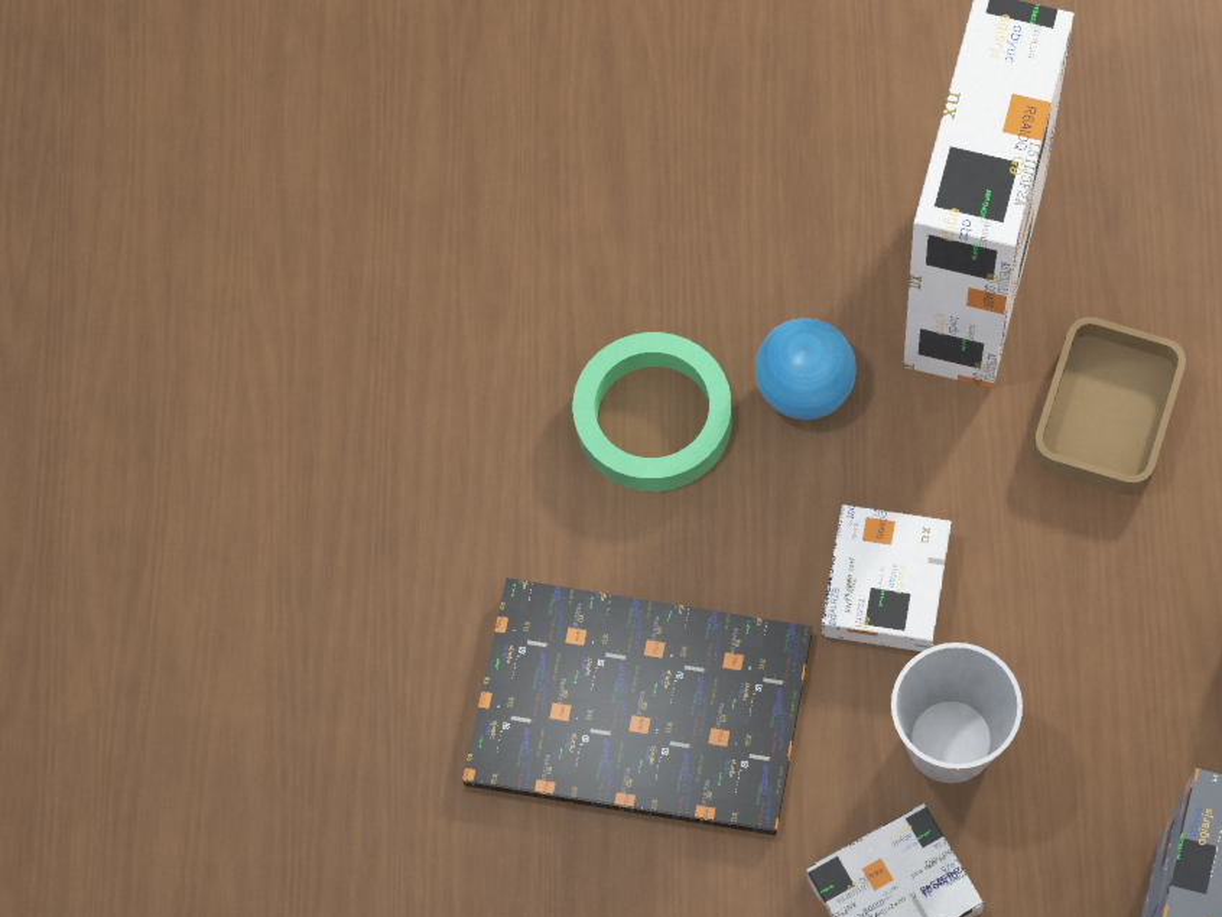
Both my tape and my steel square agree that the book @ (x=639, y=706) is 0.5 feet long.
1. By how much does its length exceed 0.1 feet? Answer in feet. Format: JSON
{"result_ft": 0.4}
